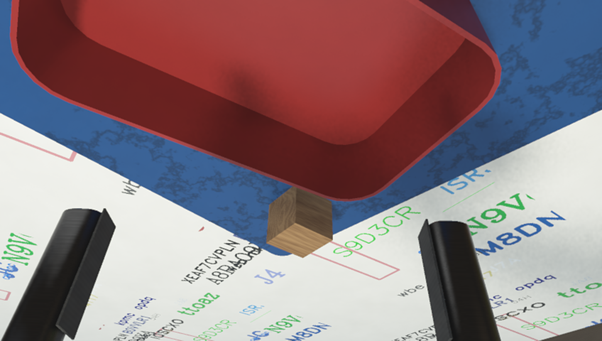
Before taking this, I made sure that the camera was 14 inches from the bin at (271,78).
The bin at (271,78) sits 14 inches from the camera.
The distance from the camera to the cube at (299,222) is 17 inches.
